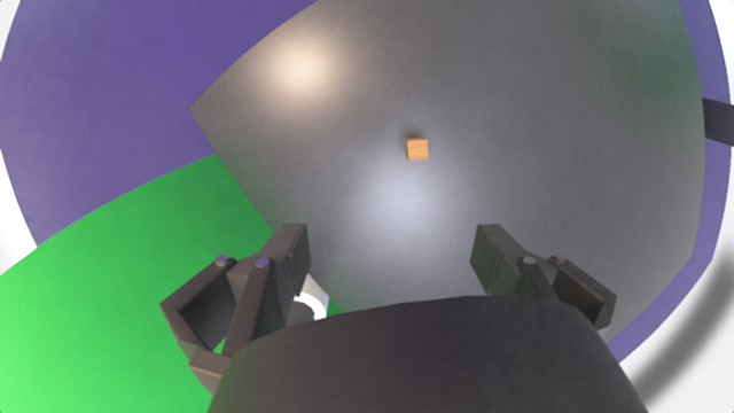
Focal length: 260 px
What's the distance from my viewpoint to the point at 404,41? 274 millimetres
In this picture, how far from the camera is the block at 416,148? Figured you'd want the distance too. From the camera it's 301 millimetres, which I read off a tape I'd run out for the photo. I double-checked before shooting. 301 millimetres
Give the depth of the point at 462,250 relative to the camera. 380 millimetres
